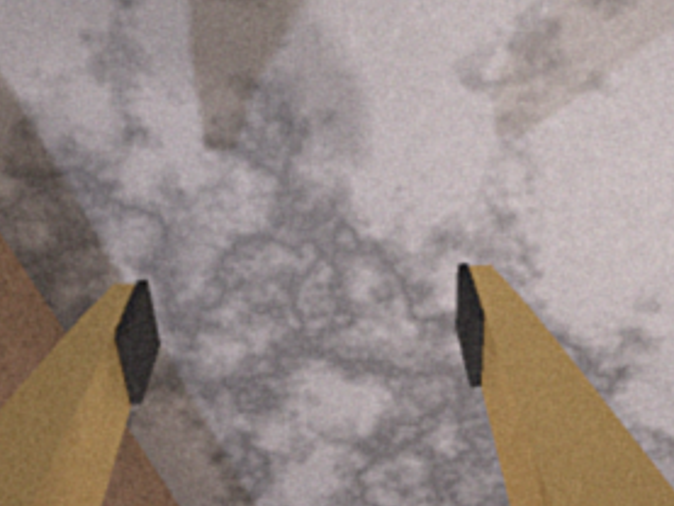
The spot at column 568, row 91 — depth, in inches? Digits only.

6.6

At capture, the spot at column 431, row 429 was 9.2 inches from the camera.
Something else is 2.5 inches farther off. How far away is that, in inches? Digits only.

11.7

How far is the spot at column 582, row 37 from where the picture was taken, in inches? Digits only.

6.3

